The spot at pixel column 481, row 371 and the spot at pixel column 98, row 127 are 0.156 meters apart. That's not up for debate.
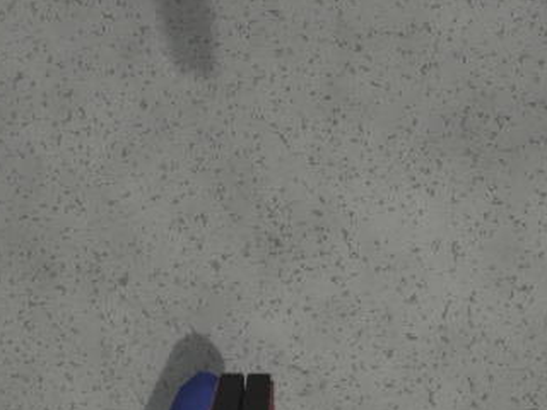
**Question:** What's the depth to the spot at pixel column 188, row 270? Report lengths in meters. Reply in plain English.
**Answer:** The spot at pixel column 188, row 270 sits 0.247 meters from the camera.

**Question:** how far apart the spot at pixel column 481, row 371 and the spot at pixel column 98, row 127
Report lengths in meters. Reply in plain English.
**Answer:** The direct distance between the spot at pixel column 481, row 371 and the spot at pixel column 98, row 127 works out to 0.156 meters.

